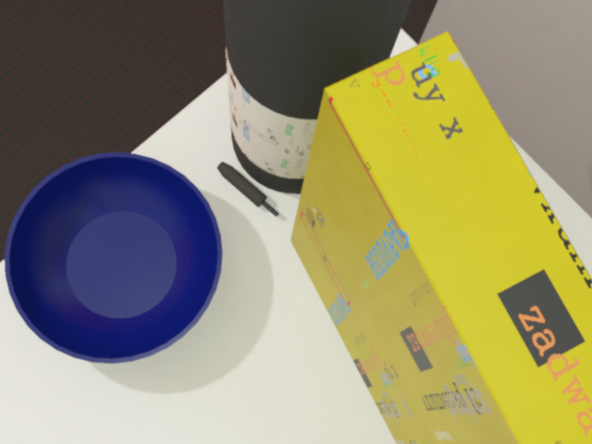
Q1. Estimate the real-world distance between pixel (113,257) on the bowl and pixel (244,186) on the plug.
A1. Roughly 100 millimeters.

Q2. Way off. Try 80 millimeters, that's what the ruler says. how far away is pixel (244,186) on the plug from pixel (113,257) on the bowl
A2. 80 millimeters.

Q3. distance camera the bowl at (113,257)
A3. Roughly 477 millimeters.

